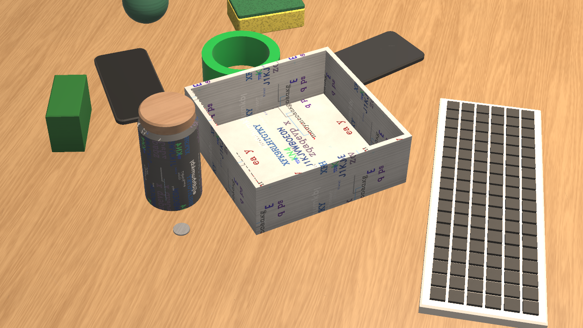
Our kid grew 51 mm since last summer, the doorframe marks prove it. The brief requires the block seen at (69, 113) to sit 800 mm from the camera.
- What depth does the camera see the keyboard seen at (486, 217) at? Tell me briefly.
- The camera is separated from the keyboard seen at (486, 217) by 1070 mm.
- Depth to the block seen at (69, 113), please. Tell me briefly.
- In camera coordinates, the block seen at (69, 113) has a depth of 1125 mm.
